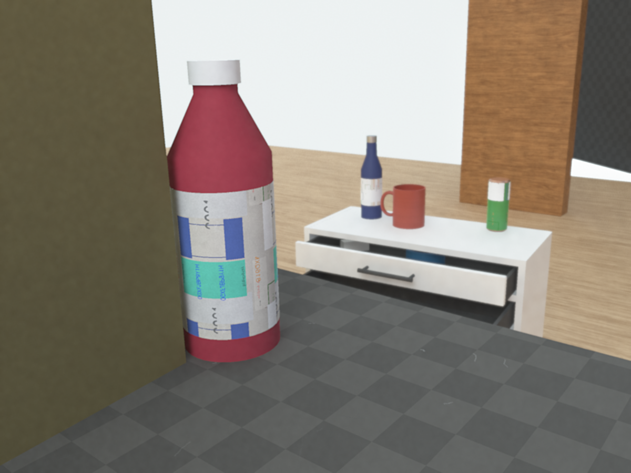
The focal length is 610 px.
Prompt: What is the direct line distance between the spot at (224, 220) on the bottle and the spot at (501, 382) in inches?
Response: 7 inches

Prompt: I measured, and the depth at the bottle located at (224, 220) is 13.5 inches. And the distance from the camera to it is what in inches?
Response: 13.5 inches

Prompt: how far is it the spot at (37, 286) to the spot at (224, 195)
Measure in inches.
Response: 4.2 inches

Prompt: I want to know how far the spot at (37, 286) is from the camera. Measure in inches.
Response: 11.1 inches

